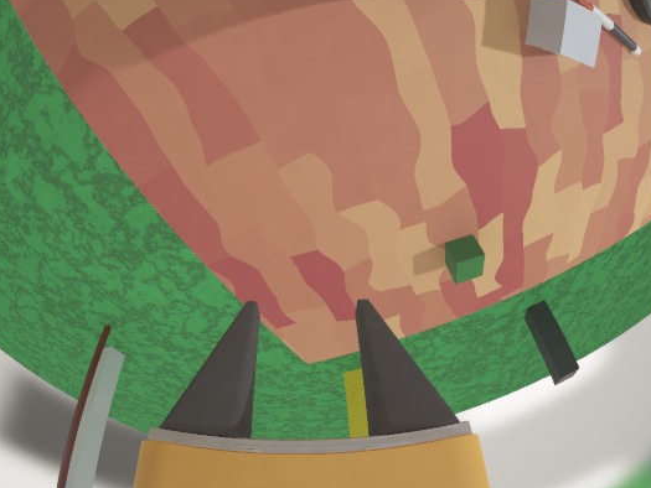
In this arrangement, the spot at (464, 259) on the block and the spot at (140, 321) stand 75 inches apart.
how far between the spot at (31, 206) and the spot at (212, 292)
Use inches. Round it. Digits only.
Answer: 41
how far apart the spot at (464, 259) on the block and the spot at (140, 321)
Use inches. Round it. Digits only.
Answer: 75
